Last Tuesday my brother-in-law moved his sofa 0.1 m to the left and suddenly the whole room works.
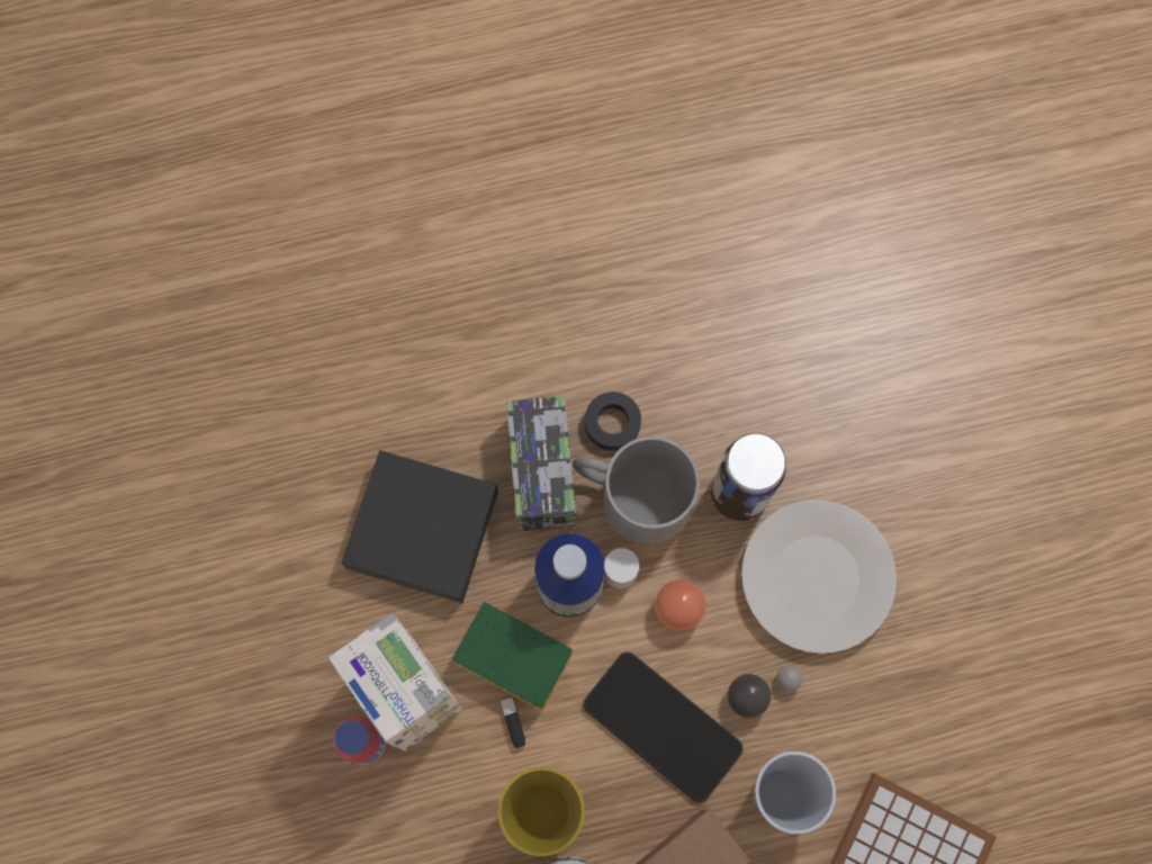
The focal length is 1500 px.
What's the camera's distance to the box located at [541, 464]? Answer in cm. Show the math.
Real span ~ 5.7 cm
Edges: (512, 466), (570, 461)
Span in the image = sqrt((570 - 512)**2 + (466 - 461)**2) = 58 px
Distance from the camera = focal length * real span / span in the image = 1500 * 5.7 / 58 = 147.4 cm
